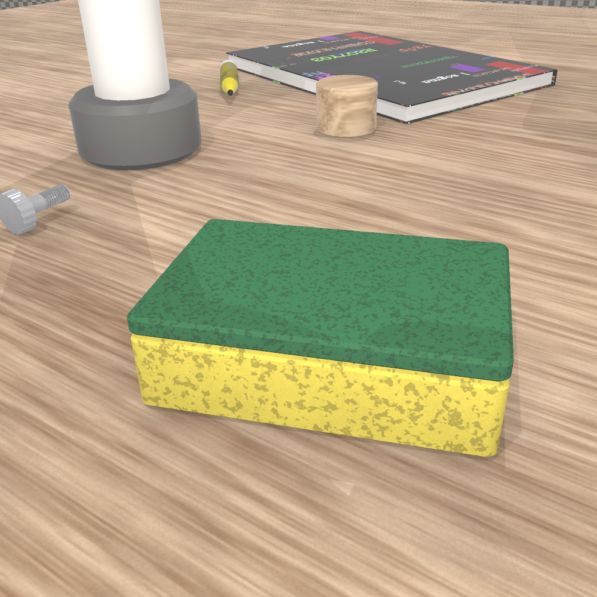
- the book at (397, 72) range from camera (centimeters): 49.3
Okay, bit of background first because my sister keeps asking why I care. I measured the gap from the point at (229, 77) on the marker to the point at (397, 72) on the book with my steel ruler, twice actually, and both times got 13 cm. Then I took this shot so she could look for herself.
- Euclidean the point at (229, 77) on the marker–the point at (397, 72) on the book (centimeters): 13
